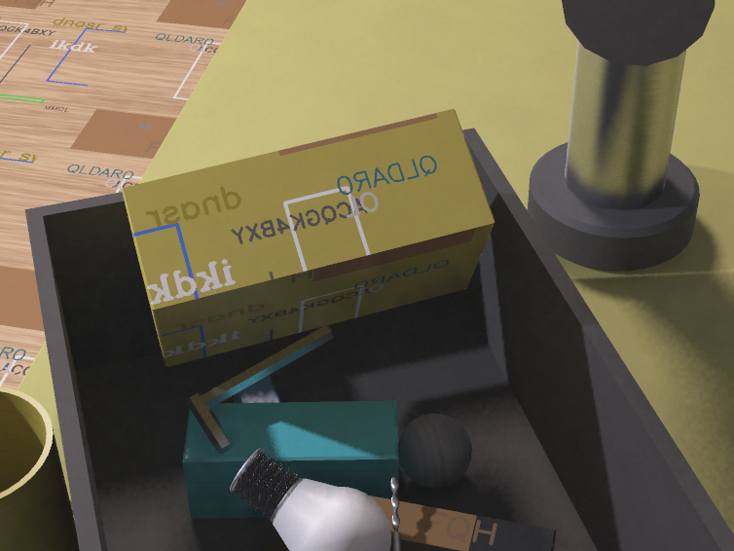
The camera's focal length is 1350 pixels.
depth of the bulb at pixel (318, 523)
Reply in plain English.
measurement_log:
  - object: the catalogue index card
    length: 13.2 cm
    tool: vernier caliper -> Its depth is about 61.1 cm.
